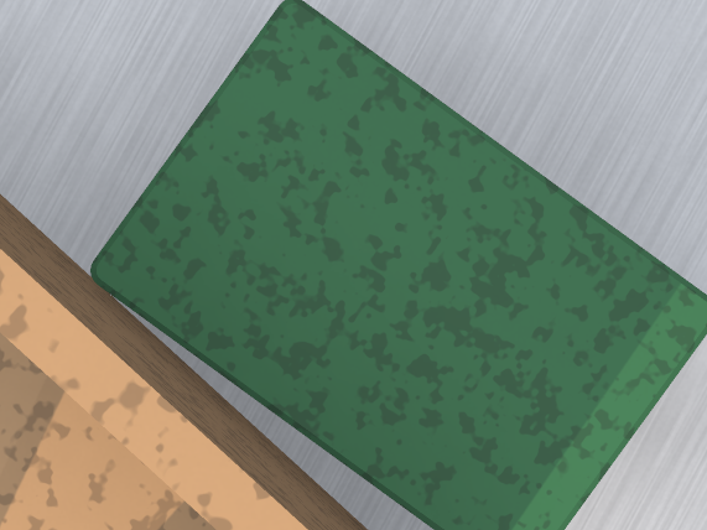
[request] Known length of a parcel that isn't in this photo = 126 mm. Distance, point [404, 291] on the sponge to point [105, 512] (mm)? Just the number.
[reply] 71
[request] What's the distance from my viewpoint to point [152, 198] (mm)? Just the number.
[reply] 525
